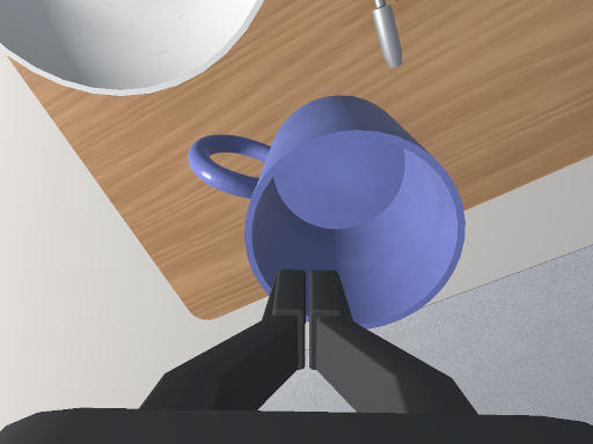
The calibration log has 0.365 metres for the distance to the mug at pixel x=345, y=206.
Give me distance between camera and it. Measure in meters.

0.365

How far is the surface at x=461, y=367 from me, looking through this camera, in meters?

1.455

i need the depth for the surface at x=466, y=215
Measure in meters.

0.372

